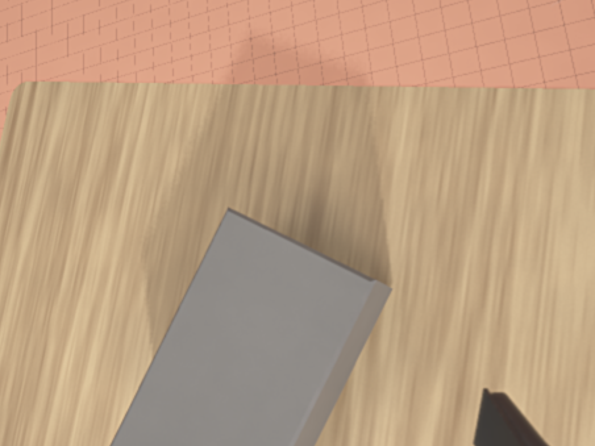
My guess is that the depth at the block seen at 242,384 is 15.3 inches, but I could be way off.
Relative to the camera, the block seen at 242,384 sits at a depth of 7.4 inches.
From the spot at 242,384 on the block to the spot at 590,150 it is 6.3 inches.
